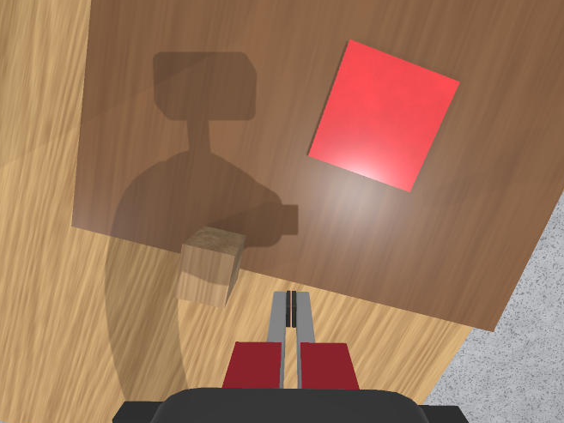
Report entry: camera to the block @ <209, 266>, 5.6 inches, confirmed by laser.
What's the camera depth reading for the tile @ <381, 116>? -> 5.9 inches from the camera.
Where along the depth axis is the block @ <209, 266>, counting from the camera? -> The depth is 5.6 inches.
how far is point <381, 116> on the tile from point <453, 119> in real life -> I get 1.8 inches.
